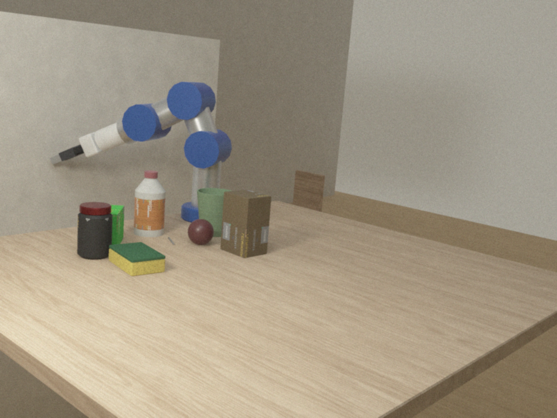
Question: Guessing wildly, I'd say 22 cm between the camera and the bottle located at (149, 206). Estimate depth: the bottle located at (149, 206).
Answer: 140 cm.

